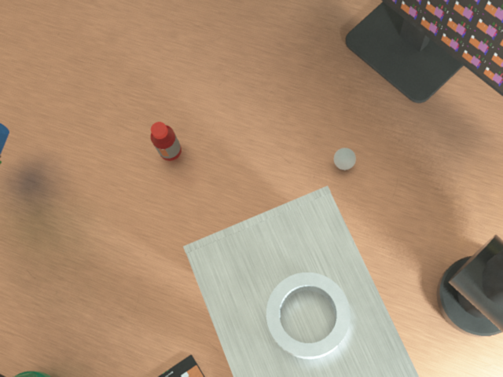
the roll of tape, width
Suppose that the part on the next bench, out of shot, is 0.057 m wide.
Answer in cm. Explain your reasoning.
Distance from the camera ≈ 82.1 cm
Endpoints: (278, 285), (337, 344)
Span in the image = √((337 − 278)² + (344 − 285)²) = 83 px
Focal length ≈ 620 px
Physical span = distance from the camera × span in the image ÷ focal length = 82.1 × 83 ÷ 620 = 11.0 cm
